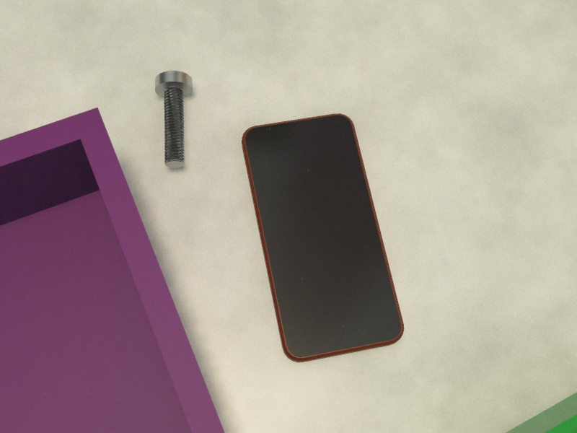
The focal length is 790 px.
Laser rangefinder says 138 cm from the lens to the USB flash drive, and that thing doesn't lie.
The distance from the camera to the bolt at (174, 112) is 47.4 cm.
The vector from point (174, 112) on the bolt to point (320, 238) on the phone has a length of 11.5 cm.
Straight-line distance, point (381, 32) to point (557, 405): 25.6 cm.
